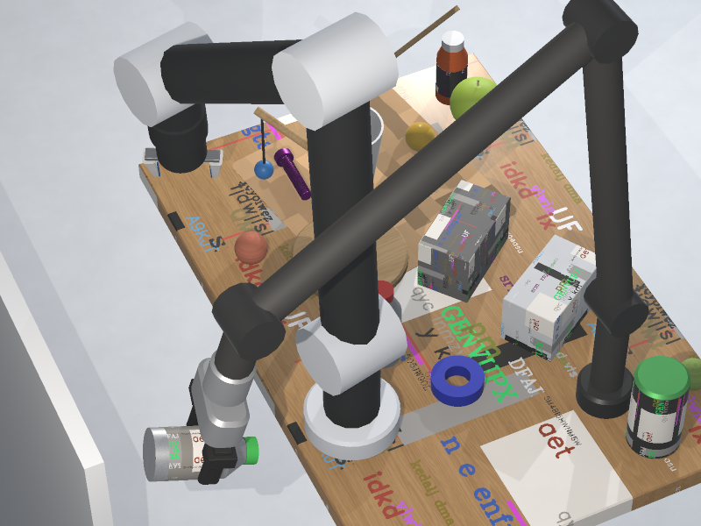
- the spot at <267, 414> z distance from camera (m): 3.6
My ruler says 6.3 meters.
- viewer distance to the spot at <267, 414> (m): 6.3
